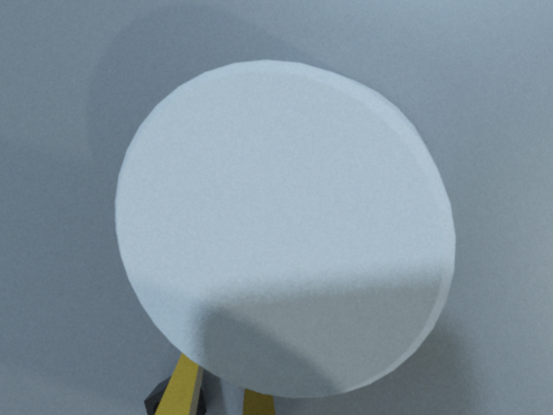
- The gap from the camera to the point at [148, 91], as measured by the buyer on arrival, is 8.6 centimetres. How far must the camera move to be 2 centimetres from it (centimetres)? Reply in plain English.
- That comes to 6.6 centimetres.
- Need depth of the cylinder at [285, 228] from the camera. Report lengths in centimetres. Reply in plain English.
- 5.5 centimetres.
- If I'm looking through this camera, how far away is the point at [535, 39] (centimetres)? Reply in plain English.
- That's 6.4 centimetres.
